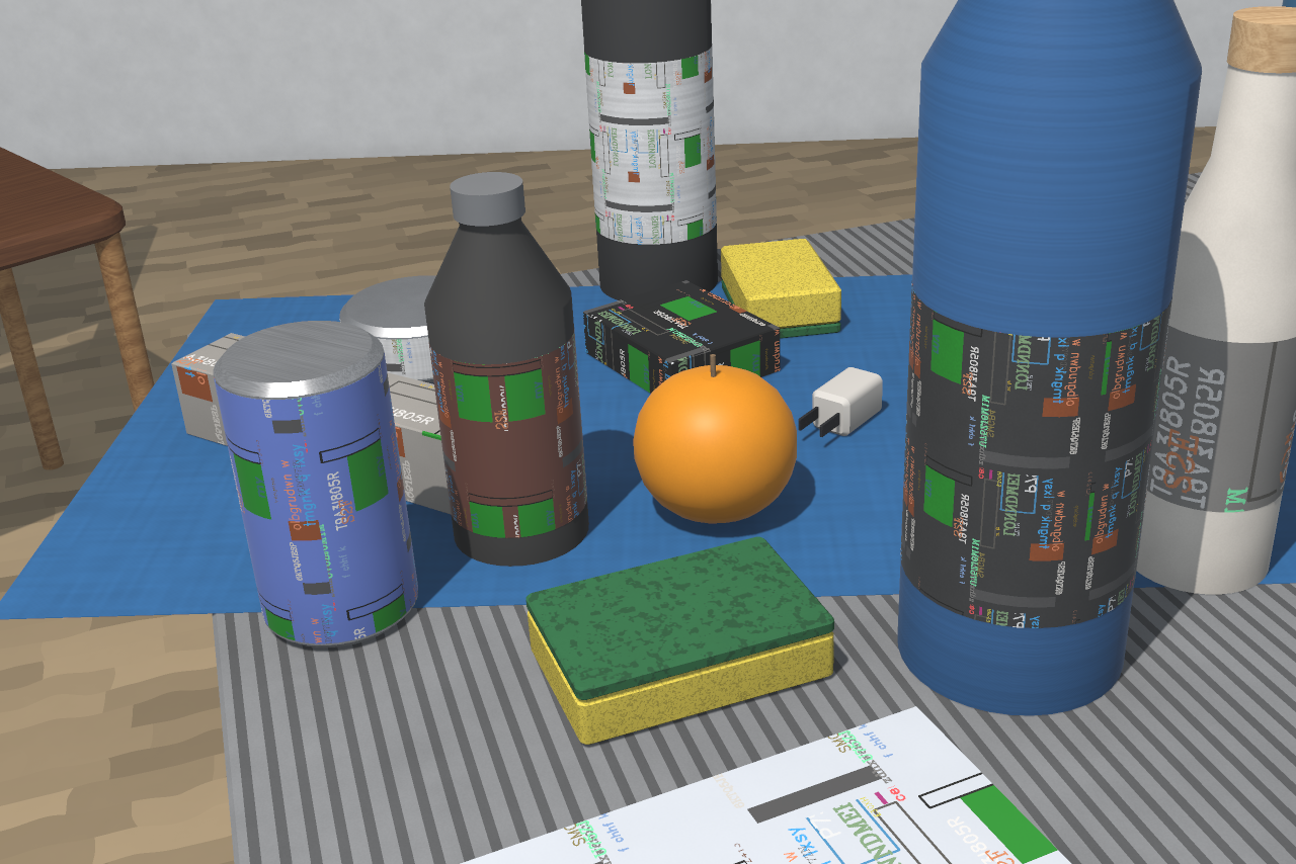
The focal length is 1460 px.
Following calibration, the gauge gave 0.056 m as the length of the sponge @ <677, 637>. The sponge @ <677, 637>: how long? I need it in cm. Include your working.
Actual size = 5.6 cm (from the question)
There's nothing to calculate: the length is 5.6 cm.
